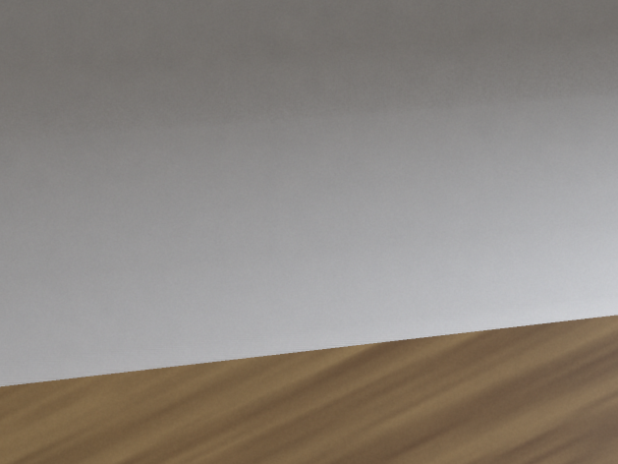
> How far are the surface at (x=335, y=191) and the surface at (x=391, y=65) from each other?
approx. 12 mm
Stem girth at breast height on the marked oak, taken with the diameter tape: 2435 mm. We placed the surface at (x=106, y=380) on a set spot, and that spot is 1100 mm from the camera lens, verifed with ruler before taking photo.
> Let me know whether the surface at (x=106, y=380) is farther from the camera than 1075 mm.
yes
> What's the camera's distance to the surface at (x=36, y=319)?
approx. 440 mm
